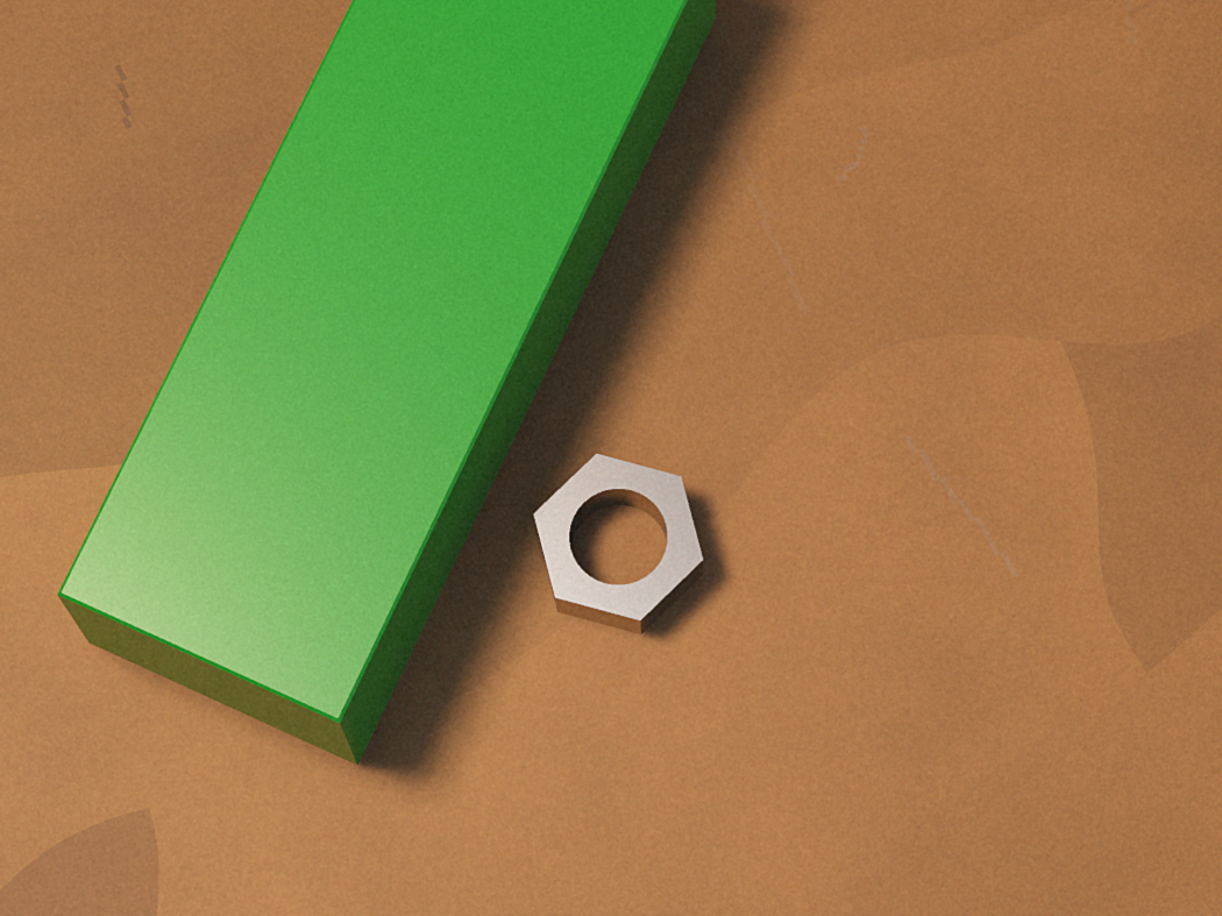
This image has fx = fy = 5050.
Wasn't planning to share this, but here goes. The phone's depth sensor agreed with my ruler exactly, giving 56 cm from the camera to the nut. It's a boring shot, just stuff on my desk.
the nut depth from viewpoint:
56 cm
